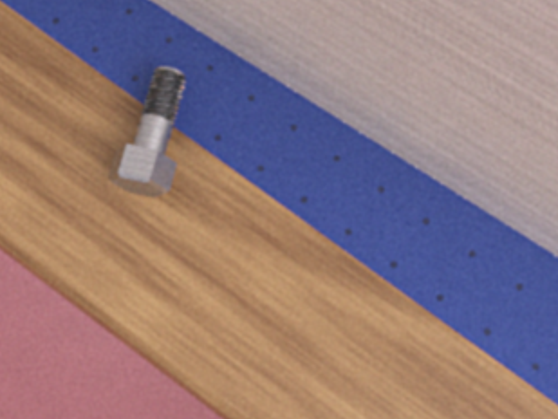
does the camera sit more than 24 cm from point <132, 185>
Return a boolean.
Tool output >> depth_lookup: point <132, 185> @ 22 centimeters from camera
false
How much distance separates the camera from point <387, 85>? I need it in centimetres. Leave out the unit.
19.9
